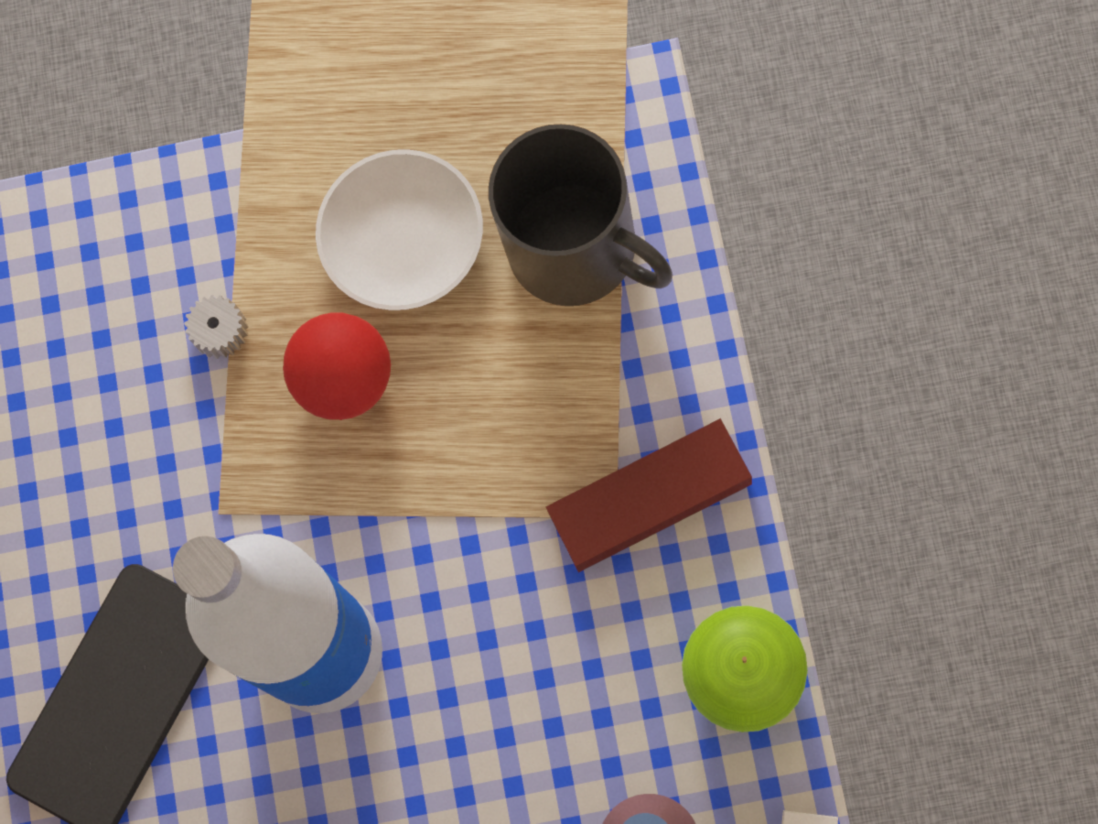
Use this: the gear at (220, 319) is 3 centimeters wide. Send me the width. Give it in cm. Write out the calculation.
Real size = 3.0 cm (your figure)
No estimate is needed, so the answer is 3.0 cm.
